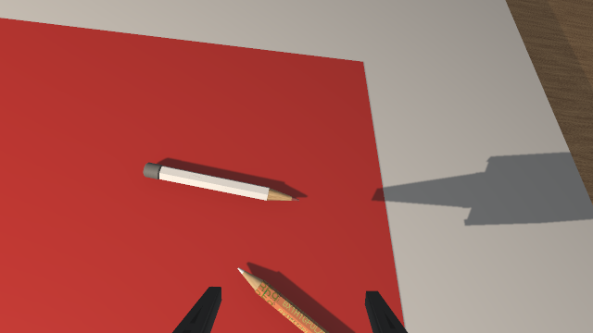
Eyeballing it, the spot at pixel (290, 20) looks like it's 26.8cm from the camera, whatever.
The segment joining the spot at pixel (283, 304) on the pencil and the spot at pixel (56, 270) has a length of 12.8cm.
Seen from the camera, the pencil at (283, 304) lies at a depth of 19.4cm.
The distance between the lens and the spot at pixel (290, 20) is 31.7cm.
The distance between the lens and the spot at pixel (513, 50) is 36cm.
